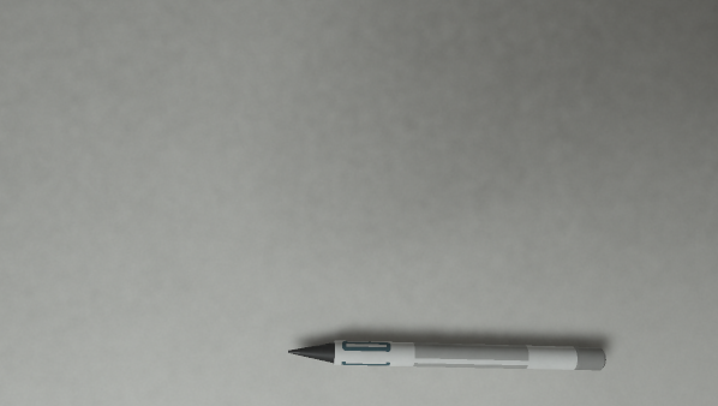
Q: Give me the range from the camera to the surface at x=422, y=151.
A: 0.248 meters
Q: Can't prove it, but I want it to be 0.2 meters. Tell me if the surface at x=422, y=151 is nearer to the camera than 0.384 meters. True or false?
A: true
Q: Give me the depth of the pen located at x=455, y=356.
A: 0.231 meters
